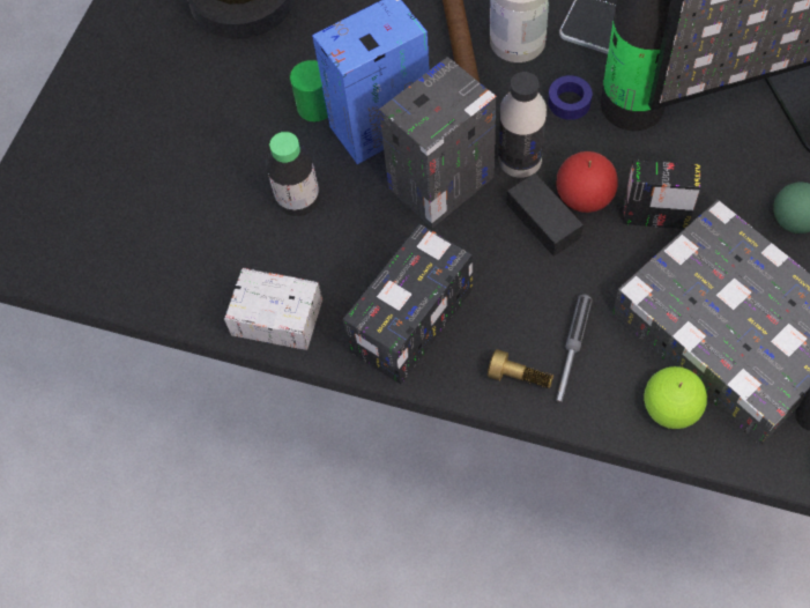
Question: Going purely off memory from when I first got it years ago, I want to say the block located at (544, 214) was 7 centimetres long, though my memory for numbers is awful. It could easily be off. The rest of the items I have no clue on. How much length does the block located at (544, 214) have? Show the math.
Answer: Depth ≈ 126.2 cm
Edges: (517, 184), (570, 243)
Span in pixels = √((570 − 517)² + (243 − 184)²) = 79 px
Focal length ≈ 1150 px
Real span = depth × span in pixels ÷ focal length = 126.2 × 79 ÷ 1150 = 8.7 cm
